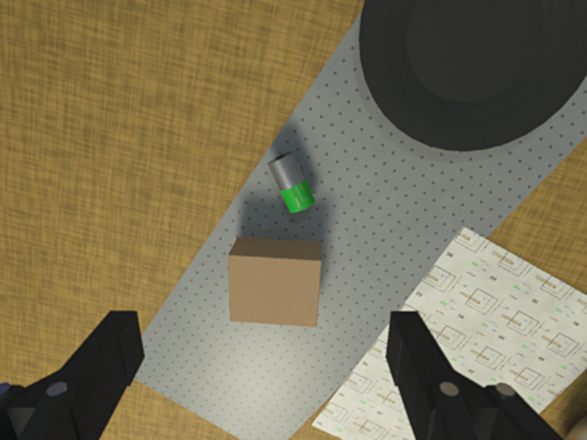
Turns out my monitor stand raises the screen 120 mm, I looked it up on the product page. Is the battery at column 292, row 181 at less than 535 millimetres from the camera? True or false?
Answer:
True
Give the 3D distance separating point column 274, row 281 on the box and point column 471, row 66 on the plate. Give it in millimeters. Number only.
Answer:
249
